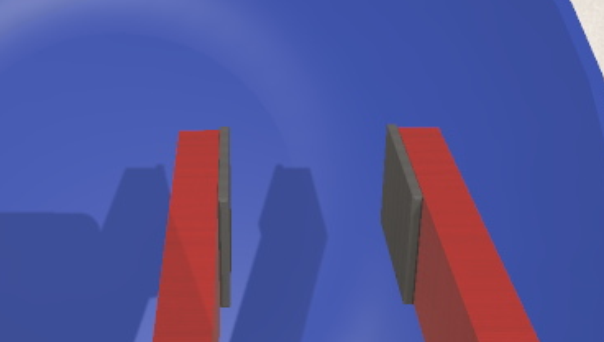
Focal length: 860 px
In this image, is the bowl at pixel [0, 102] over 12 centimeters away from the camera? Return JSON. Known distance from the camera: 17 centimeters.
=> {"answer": true}
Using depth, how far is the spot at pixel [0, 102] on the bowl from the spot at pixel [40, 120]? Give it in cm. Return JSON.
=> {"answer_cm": 1}
